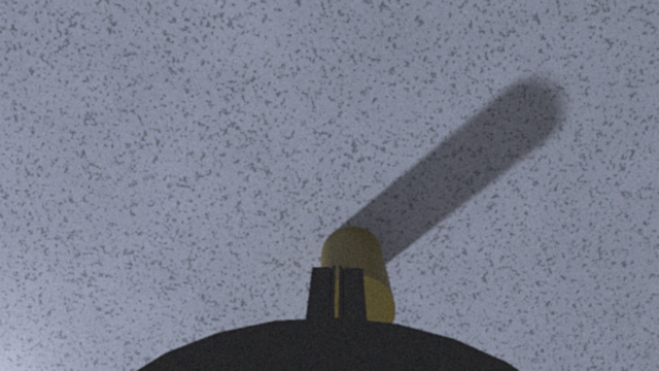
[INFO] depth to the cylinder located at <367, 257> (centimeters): 19.9
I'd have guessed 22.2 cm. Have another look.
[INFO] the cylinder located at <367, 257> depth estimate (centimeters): 19.9
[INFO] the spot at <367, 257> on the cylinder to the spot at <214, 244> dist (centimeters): 7.8
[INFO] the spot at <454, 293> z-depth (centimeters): 24.1
